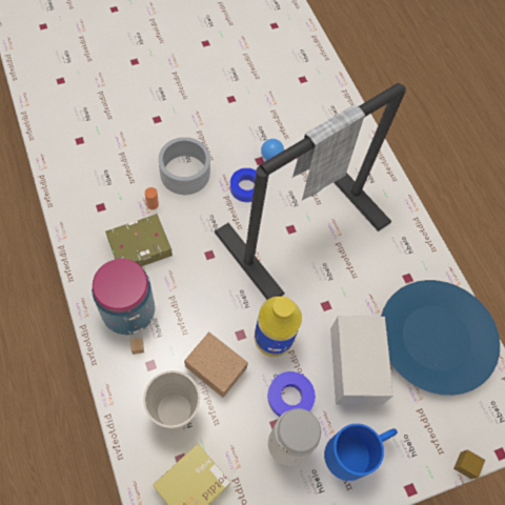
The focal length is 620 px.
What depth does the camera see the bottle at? about 88.5 centimeters
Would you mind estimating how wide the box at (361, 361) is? about 8.2 centimeters
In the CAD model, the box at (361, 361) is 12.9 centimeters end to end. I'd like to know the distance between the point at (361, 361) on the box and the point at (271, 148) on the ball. about 40.9 centimeters
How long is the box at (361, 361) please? 12.9 centimeters
